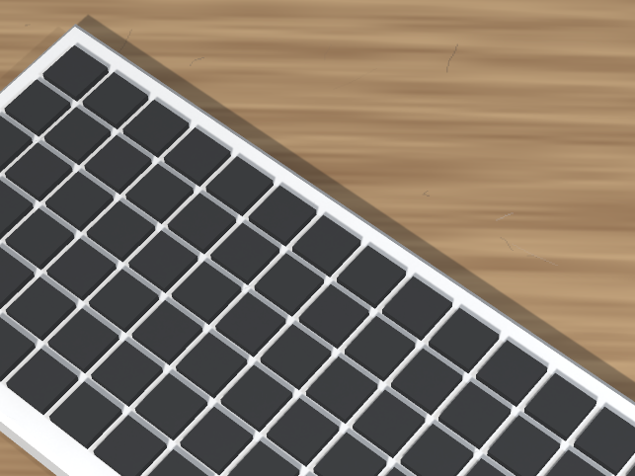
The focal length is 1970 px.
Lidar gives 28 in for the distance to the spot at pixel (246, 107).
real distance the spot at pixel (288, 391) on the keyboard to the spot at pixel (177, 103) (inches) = 5
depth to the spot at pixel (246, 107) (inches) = 28
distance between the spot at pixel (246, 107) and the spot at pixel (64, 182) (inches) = 3
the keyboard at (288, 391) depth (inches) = 25
